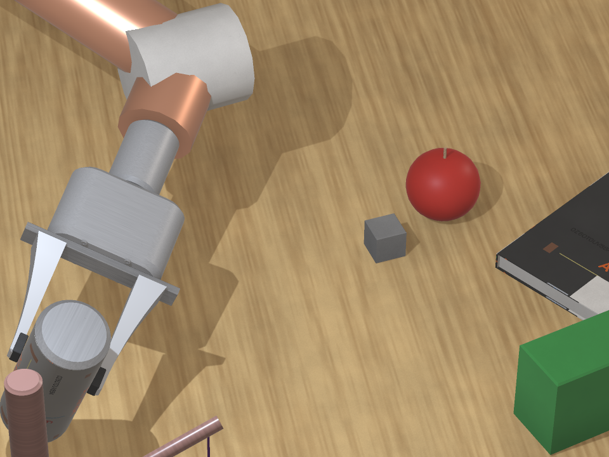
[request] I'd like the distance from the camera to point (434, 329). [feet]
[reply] 6.3 feet
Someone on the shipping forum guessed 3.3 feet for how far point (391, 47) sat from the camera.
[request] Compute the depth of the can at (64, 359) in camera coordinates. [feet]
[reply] 5.4 feet
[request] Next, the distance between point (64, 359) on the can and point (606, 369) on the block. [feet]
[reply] 1.3 feet
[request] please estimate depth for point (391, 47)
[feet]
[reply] 7.3 feet
